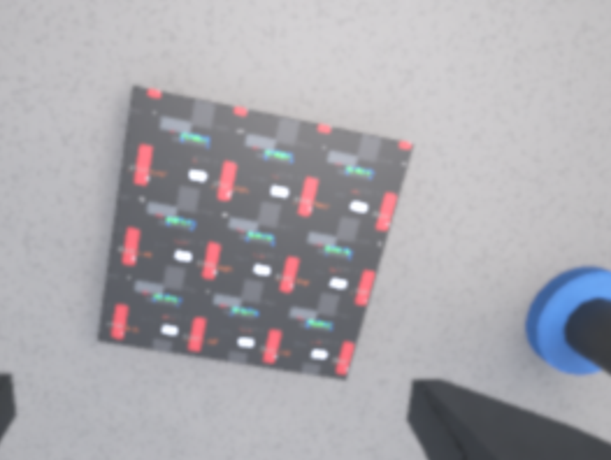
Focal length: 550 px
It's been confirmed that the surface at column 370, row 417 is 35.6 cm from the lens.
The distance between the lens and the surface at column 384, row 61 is 31 cm.
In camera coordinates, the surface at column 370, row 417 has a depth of 35.6 cm.
